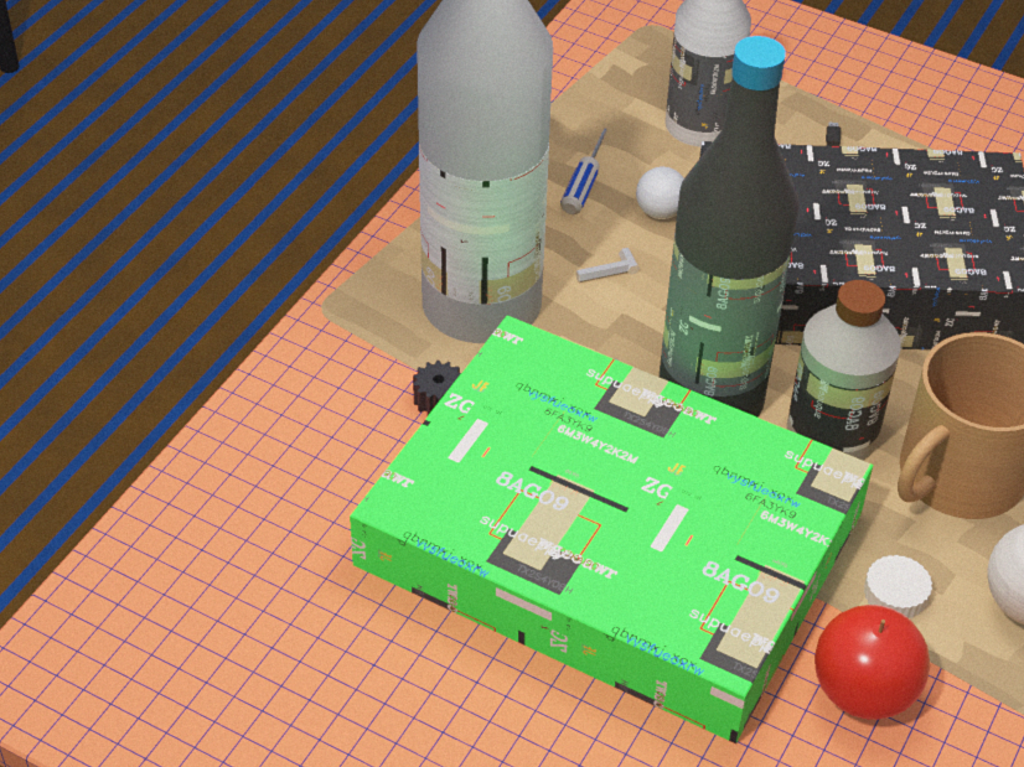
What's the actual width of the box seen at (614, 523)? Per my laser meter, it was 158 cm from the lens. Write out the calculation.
Depth = 158.0 cm, as given
Edge pixels: (421, 425), (809, 607)
Size in pixels = sqrt((809 - 421)^2 + (607 - 425)^2) = 429 px
Focal length ≈ 1920 px
Real size = depth * size in pixels / focal length = 158.0 * 429 / 1920 = 35.3 cm
